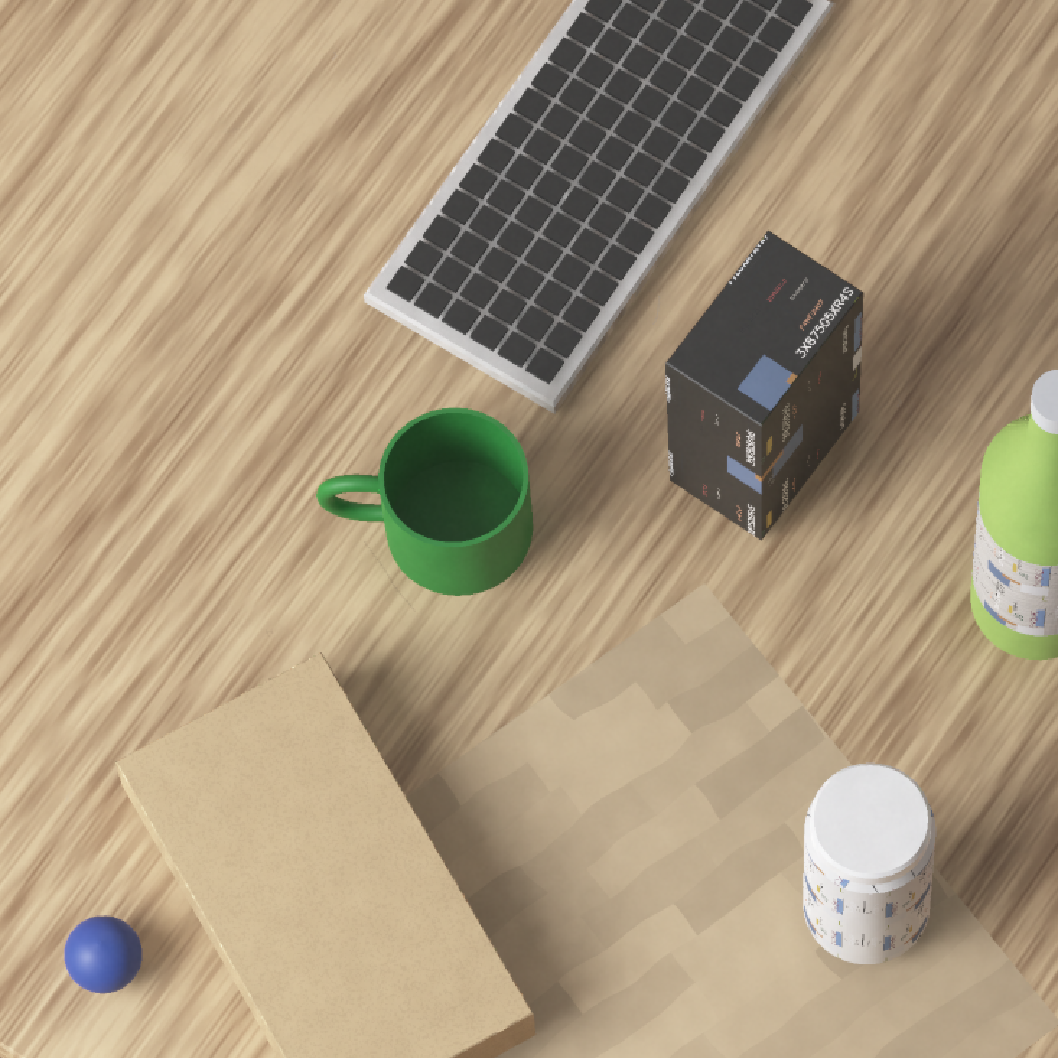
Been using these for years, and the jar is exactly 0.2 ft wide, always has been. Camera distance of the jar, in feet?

9.9 ft

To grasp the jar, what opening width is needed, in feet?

0.2 ft

